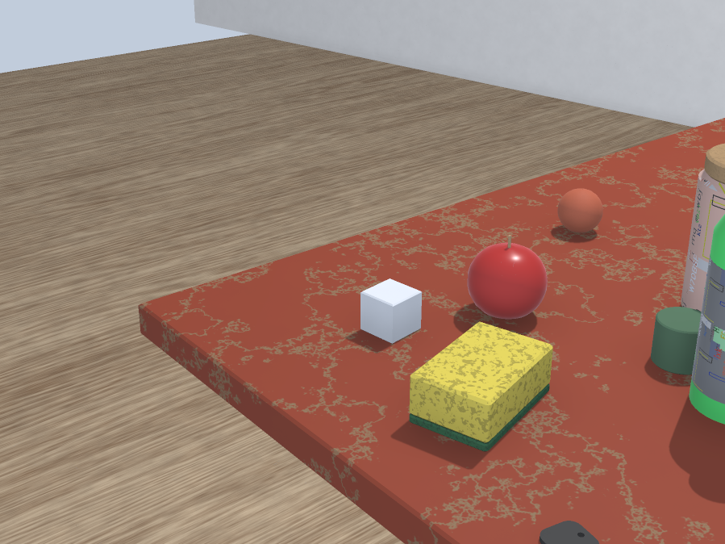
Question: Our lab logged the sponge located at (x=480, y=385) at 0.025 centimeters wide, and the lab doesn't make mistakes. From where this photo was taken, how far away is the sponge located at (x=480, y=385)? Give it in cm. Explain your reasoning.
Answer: 0.025 centimeters can't be right, so I'll go by the picture.
Actual size: about 8.0 cm
Opposite edges: (427, 362), (534, 404)
Size in the image = sqrt((534 - 427)^2 + (404 - 362)^2) = 115 px
Focal length: about 1010 px
Distance = focal length * actual size / size in the image = 1010 * 8.0 / 115 = 70.3 cm
